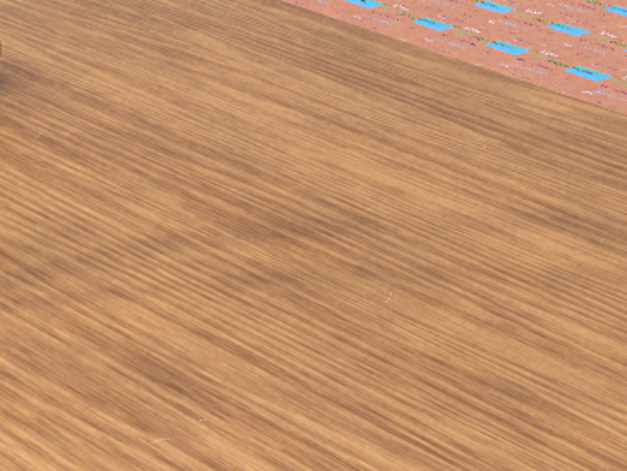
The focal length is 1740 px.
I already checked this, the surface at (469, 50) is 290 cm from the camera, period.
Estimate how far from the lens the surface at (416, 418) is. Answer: 52.8 cm
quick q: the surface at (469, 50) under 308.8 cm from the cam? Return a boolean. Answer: True
